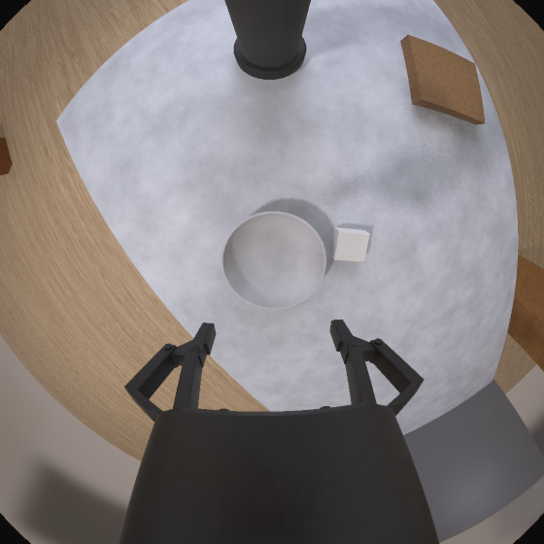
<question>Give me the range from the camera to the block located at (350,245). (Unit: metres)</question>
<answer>Approximately 0.282 metres.</answer>
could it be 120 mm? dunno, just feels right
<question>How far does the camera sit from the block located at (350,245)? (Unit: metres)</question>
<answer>0.282 metres from the camera.</answer>
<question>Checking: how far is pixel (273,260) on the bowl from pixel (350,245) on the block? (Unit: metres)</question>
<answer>Looks like 0.106 metres.</answer>
